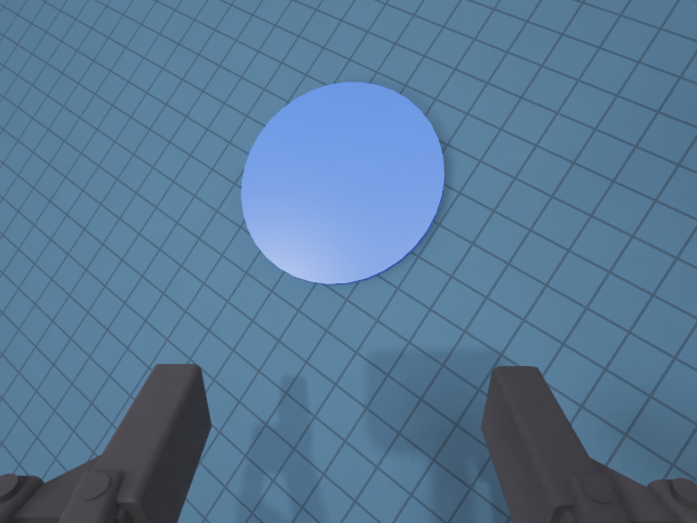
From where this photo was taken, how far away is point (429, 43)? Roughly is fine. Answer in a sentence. The distance between the lens and point (429, 43) is 0.22 m.
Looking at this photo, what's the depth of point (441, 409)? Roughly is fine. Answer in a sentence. The depth of point (441, 409) is 0.18 m.
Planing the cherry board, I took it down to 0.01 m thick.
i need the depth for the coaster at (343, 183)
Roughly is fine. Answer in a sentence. The camera depth at the coaster at (343, 183) is 0.21 m.
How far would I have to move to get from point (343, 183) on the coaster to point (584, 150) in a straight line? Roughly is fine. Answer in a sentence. As the crow flies, point (343, 183) on the coaster to point (584, 150) is 0.11 m.
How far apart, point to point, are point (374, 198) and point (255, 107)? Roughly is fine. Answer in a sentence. A string stretched from point (374, 198) to point (255, 107) would measure 0.09 m.
